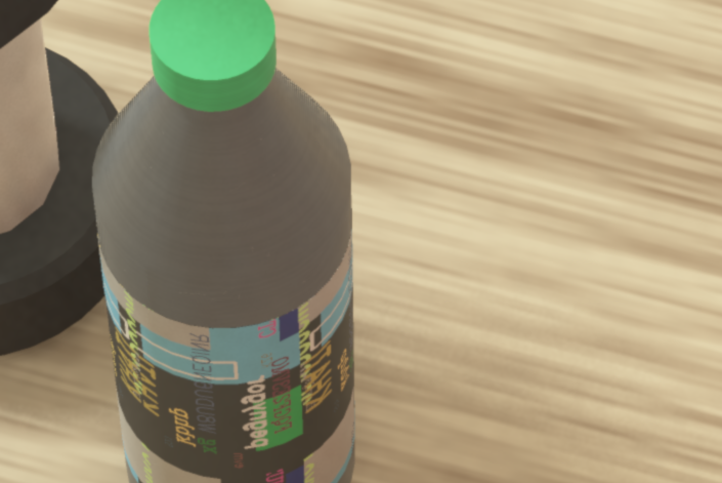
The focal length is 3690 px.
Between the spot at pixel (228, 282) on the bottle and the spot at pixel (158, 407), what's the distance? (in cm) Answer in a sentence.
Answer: It's about 7.4 cm.
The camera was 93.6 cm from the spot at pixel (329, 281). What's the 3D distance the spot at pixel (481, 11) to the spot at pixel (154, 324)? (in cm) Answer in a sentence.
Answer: I get 23.5 cm.
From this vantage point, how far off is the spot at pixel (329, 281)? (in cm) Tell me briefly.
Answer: According to the information above, 93.6 cm.
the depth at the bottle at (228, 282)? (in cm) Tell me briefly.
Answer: 91.1 cm from the camera.
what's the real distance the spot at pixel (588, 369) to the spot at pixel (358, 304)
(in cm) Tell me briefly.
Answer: Straight line: 7 cm.
